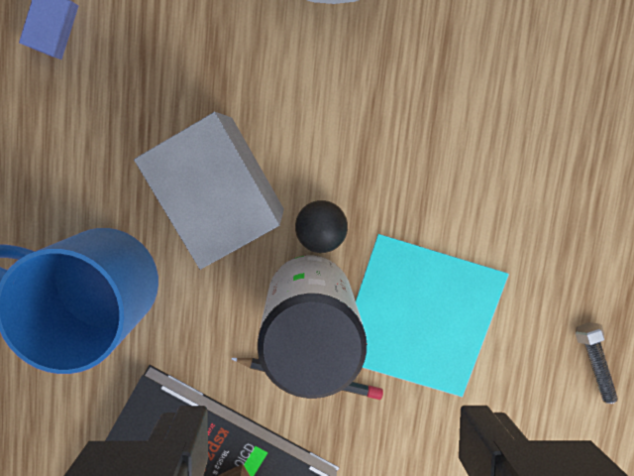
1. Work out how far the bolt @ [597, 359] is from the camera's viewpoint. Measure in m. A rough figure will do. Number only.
0.46
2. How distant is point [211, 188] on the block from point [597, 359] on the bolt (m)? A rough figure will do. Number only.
0.33
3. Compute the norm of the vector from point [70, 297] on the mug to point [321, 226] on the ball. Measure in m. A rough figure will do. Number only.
0.21
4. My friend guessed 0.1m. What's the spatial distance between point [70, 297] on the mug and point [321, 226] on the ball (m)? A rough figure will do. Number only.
0.21
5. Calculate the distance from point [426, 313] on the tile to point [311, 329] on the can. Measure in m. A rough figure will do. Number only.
0.15
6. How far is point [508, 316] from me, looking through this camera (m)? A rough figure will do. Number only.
0.46
